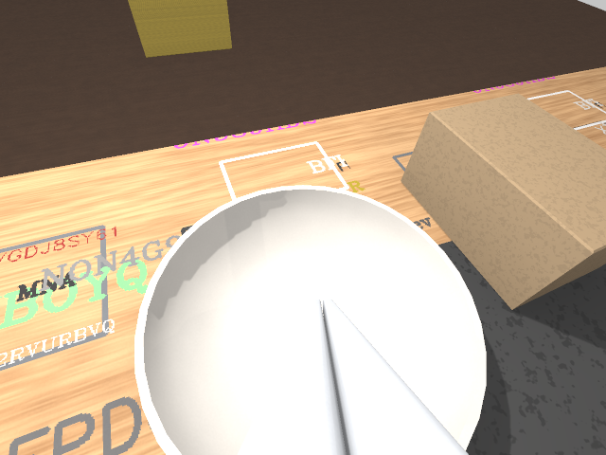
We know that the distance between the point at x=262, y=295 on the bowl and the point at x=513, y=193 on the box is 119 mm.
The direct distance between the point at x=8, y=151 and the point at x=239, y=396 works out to 1833 mm.
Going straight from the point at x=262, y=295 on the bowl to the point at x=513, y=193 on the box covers 119 mm.
